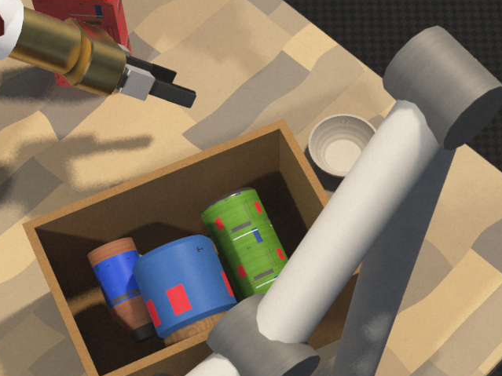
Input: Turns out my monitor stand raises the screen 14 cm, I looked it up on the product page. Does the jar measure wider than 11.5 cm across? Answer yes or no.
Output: No
